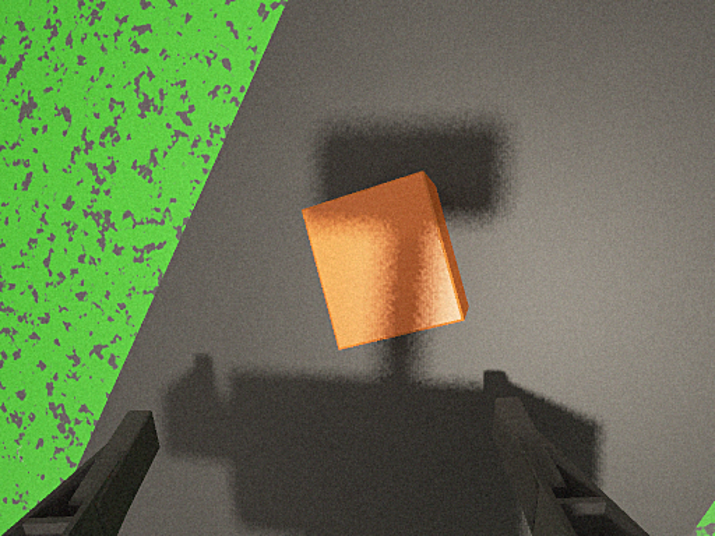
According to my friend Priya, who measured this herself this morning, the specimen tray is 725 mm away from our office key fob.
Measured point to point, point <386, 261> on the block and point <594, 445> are 97 mm apart.
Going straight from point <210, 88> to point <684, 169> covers 174 mm.
